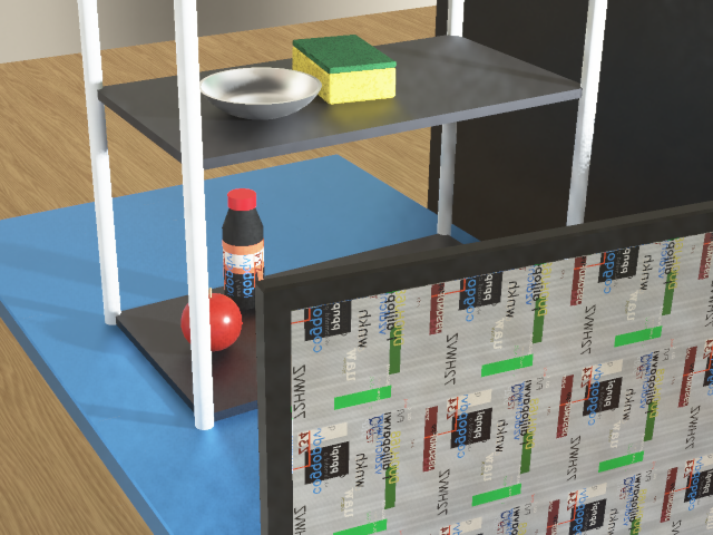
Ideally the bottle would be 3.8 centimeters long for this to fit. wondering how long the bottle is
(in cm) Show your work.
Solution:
Depth ≈ 127.7 cm
Edge pixels: (242, 188), (242, 309)
Size in the image = 309 - 188 = 121 px
Focal length ≈ 1200 px
Physical size = depth * size in the image / focal length = 127.7 * 121 / 1200 = 12.9 cm
